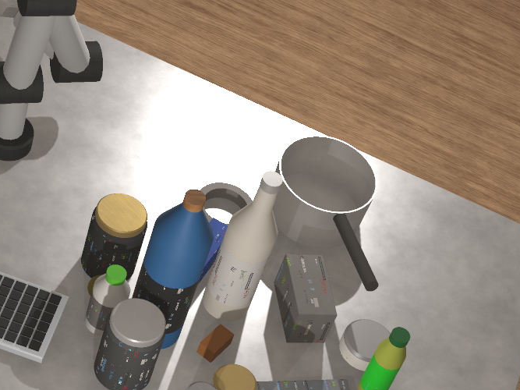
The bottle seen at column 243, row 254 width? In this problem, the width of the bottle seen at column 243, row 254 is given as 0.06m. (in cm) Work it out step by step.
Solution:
Actual size: about 6.0 cm, as given
So the width is 6.0 cm.
